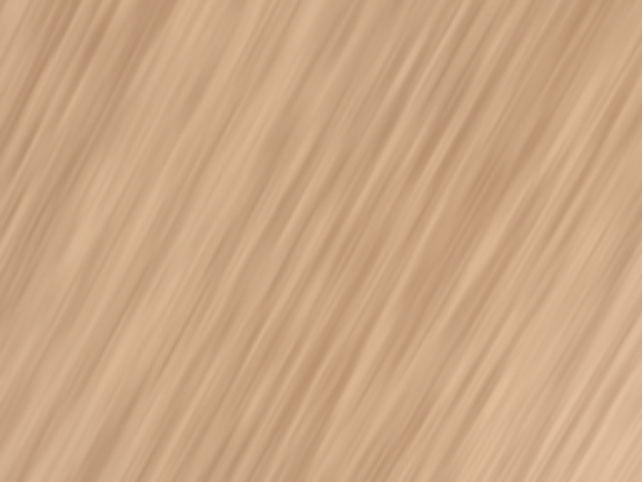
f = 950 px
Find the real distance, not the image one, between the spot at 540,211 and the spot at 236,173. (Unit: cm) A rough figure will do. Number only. 5
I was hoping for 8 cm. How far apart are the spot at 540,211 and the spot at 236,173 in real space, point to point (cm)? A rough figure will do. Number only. 5
